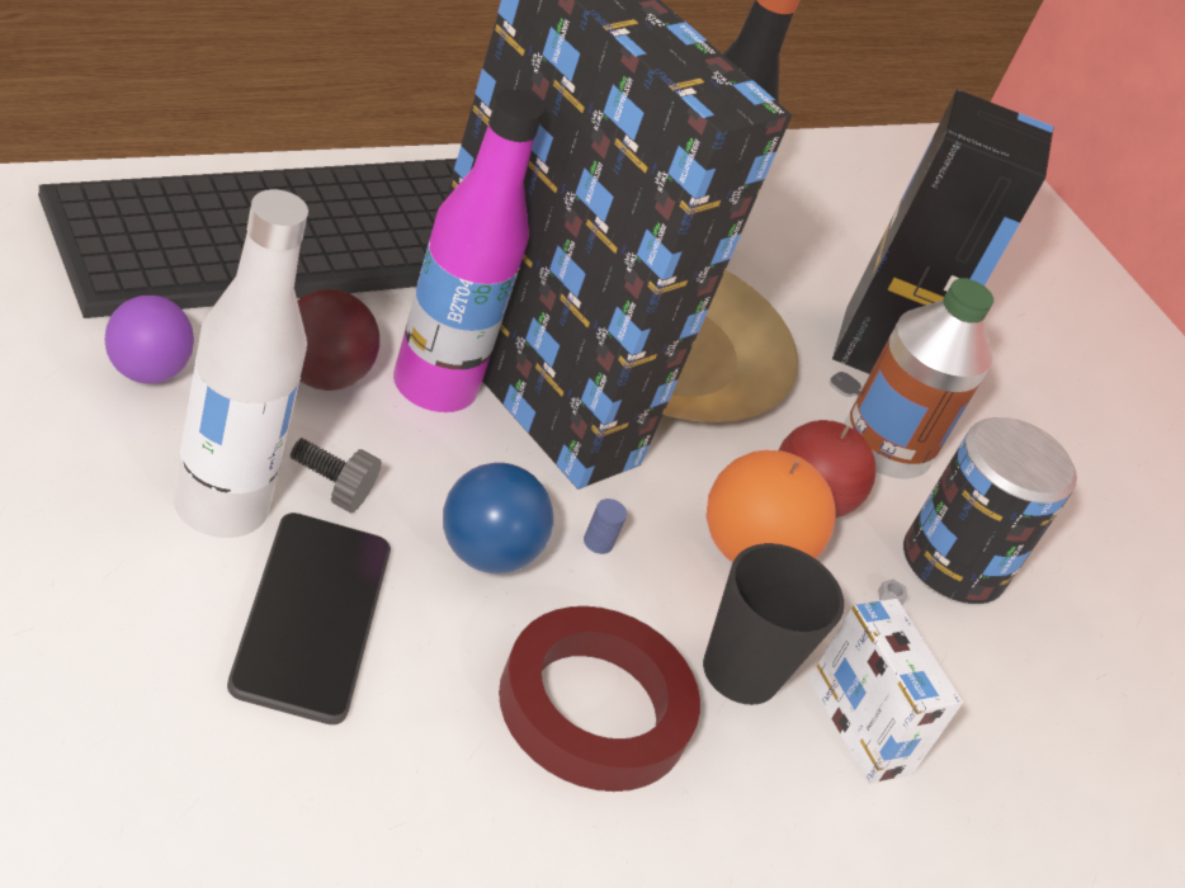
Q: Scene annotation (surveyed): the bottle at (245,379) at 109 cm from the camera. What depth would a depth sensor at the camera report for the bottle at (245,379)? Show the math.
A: Depth = 109.0 cm (from the question)
There's nothing to calculate: the depth is 109.0 cm.
